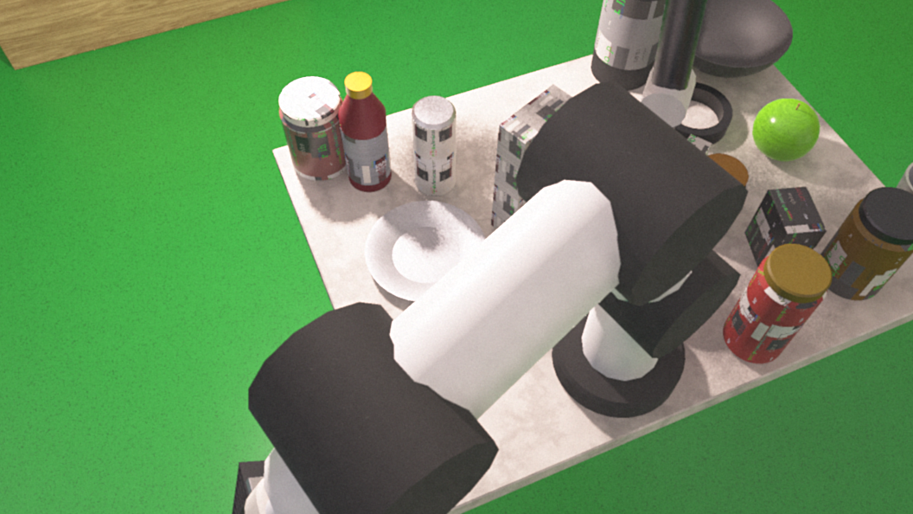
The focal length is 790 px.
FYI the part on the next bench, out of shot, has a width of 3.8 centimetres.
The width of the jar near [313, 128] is 6.8 centimetres.
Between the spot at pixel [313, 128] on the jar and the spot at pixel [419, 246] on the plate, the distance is 19.1 centimetres.
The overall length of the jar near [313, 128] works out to 12.8 centimetres.
